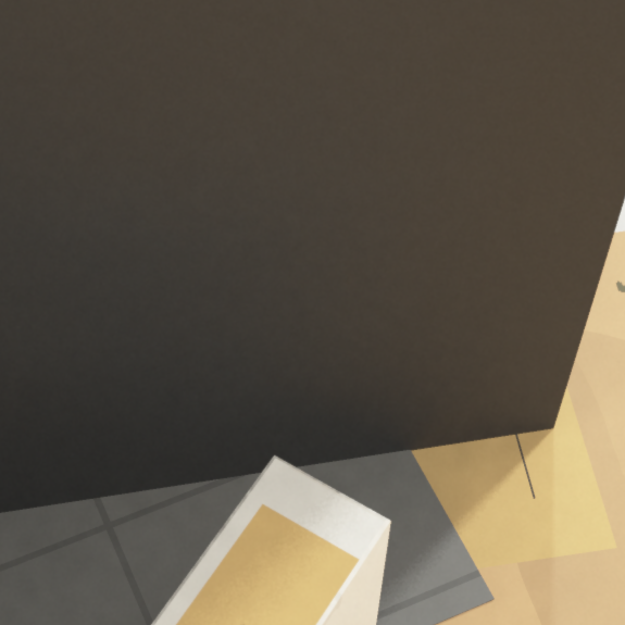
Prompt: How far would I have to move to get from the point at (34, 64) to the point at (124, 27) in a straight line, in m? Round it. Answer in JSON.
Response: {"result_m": 0.02}

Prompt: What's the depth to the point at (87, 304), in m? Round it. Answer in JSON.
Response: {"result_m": 0.33}

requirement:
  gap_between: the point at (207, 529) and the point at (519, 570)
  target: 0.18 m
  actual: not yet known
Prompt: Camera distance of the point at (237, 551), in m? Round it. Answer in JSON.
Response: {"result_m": 0.3}

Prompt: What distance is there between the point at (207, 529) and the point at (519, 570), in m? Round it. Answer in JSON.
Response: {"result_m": 0.08}

